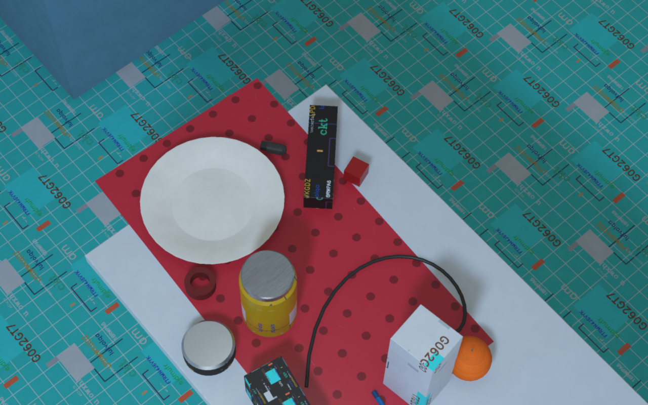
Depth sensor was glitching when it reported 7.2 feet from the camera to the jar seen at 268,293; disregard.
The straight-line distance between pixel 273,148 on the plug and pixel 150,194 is 0.7 feet.
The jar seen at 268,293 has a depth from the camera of 6.2 feet.
